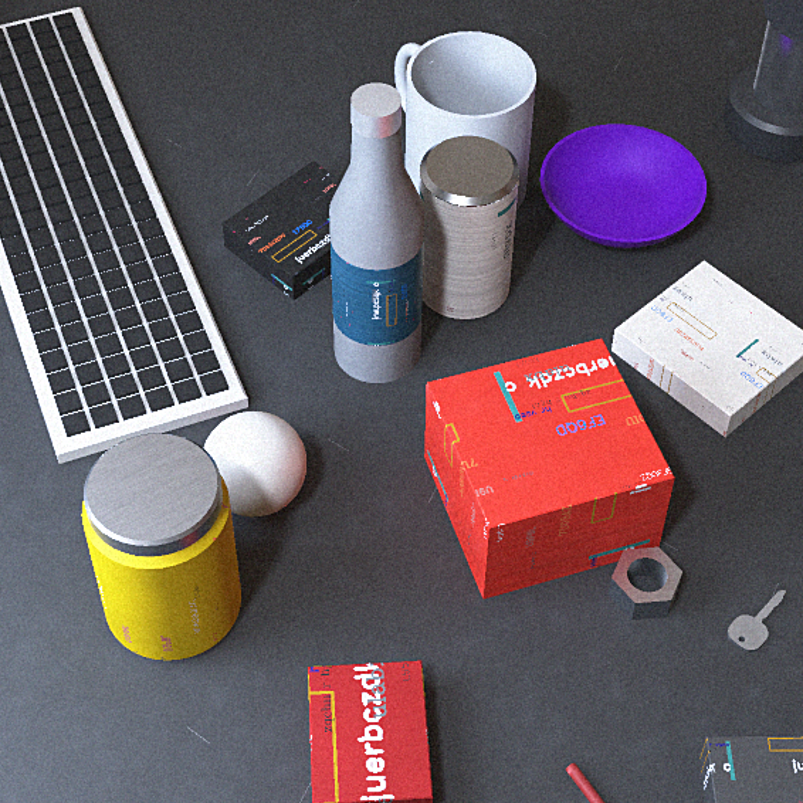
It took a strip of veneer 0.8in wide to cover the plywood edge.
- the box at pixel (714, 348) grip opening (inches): 4.2
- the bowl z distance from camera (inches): 50.5
